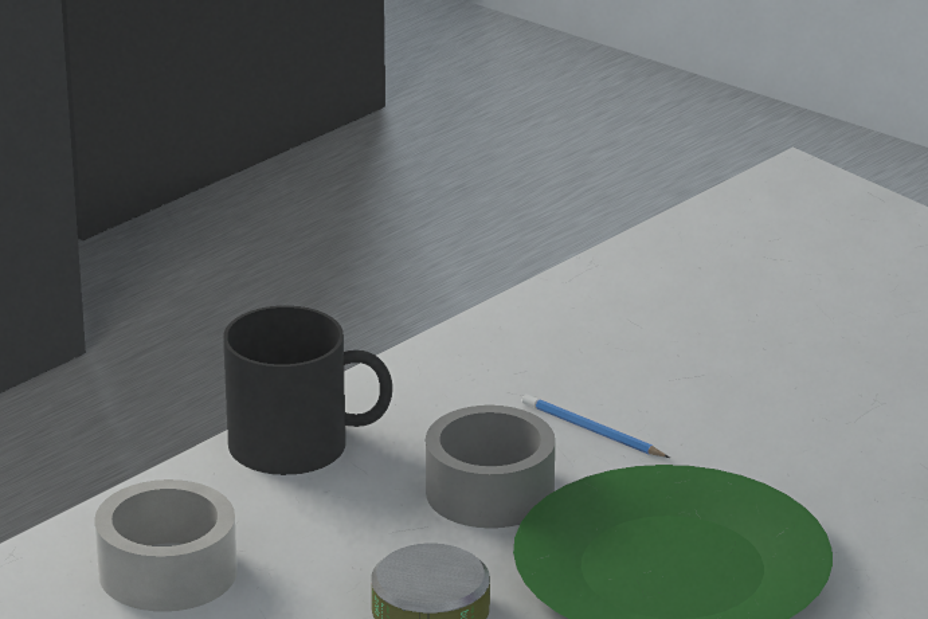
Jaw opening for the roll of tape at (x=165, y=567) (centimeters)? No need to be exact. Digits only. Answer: 10
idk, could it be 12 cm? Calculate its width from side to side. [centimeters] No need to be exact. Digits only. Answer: 10
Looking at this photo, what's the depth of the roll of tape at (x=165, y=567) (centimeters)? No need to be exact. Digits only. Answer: 256
